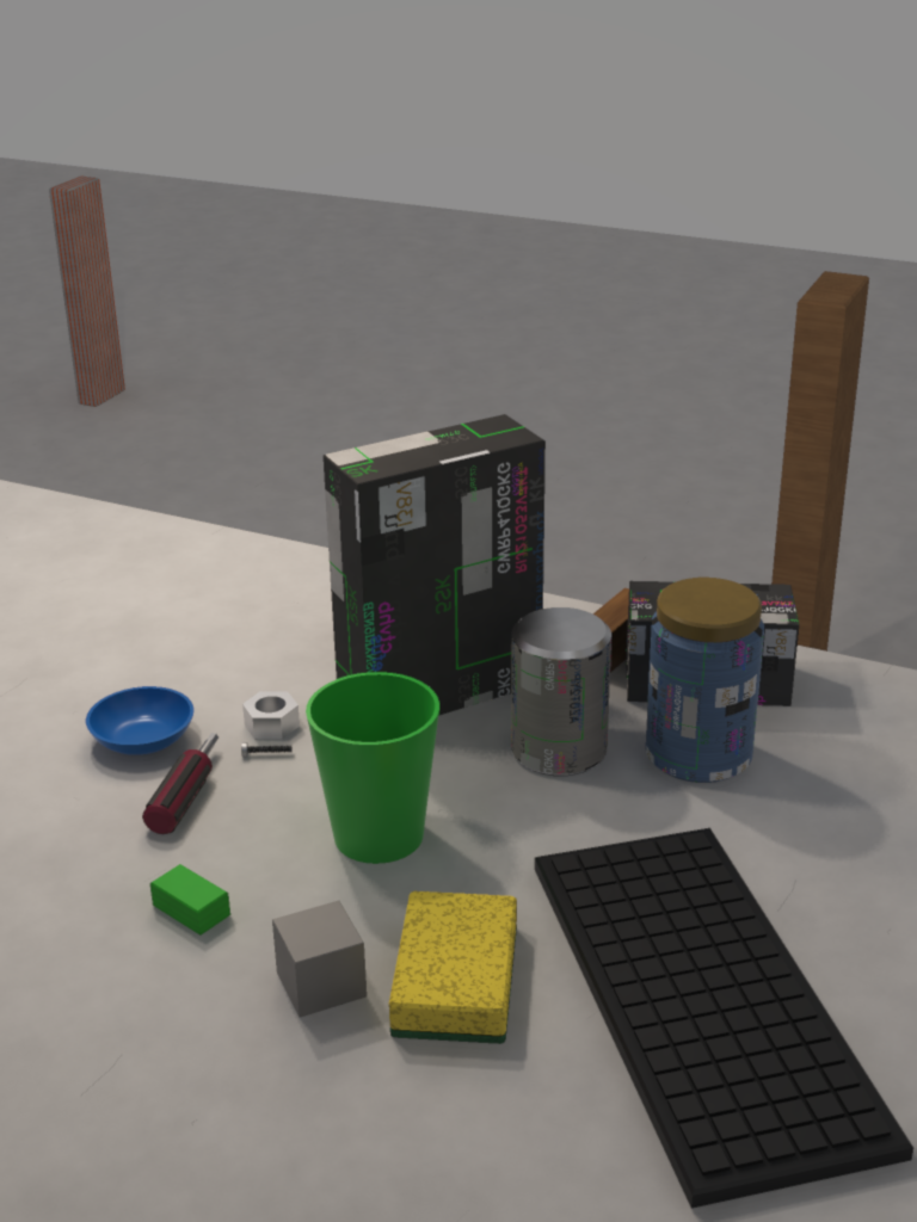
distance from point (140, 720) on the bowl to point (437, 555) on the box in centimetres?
27.8 cm
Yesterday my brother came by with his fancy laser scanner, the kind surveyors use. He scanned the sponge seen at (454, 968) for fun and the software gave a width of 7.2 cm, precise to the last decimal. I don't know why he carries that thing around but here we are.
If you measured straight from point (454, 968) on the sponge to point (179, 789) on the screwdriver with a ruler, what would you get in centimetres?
28.4 cm
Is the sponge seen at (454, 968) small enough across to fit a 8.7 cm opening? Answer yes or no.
Yes
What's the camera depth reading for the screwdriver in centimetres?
119.2 cm
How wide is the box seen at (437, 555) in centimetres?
17.1 cm
